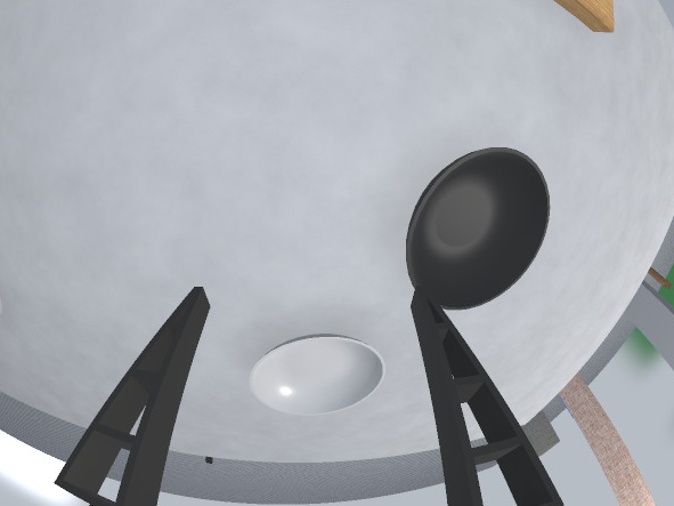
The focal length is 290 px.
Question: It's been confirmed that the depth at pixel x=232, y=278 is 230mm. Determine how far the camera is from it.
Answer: From what you told me, 230mm.

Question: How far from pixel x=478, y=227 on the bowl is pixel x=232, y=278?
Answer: Straight line: 219mm.

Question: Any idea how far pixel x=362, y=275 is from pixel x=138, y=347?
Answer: Straight line: 251mm.

